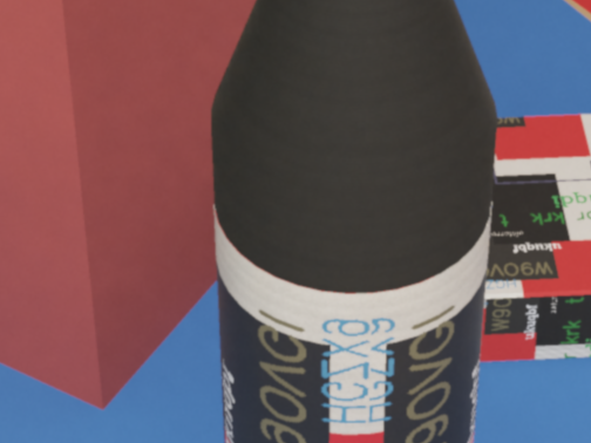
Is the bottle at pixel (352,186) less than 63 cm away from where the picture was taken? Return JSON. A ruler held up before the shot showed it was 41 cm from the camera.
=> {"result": true}
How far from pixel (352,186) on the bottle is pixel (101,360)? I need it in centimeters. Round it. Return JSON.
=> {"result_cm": 16}
